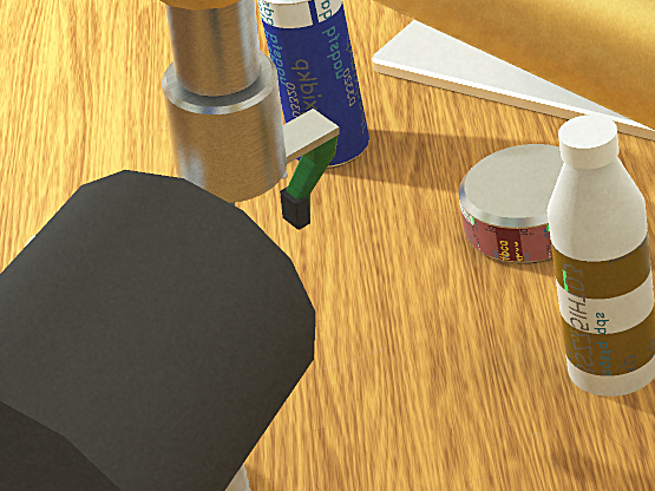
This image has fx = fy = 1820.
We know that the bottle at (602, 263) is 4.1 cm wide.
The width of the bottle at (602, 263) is 4.1 cm.
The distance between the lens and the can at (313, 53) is 93.6 cm.
